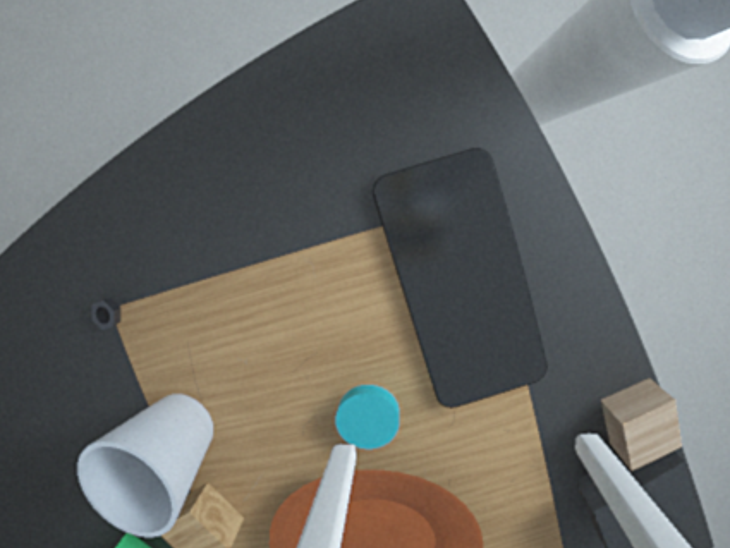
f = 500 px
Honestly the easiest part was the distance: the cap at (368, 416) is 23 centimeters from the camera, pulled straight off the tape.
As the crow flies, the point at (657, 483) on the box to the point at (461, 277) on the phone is 14.9 centimeters.
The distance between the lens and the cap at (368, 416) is 23 centimeters.
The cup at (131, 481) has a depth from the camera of 21.2 centimeters.
